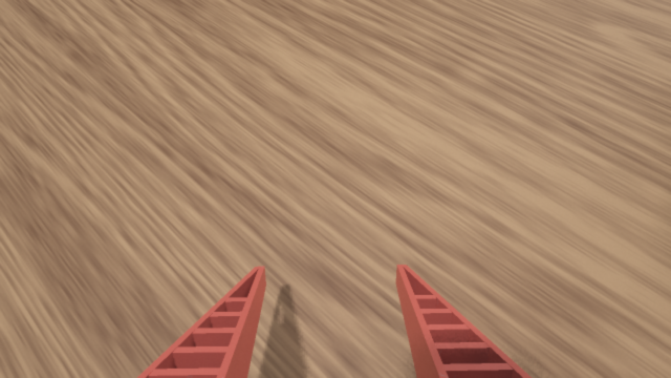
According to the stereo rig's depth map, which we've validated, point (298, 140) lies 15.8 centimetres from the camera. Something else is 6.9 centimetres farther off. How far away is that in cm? 22.7 centimetres
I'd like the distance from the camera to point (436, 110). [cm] around 15.8 centimetres
